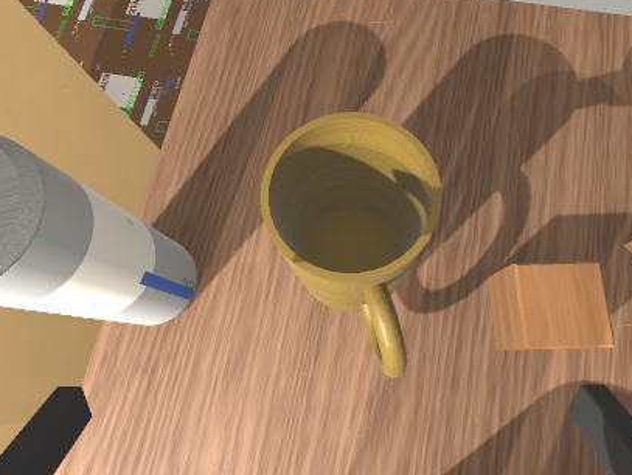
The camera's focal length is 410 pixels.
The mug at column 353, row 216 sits 25 cm from the camera.
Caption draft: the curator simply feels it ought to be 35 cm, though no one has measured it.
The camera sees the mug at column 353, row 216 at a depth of 25 cm.
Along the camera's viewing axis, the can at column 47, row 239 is 13 cm out.
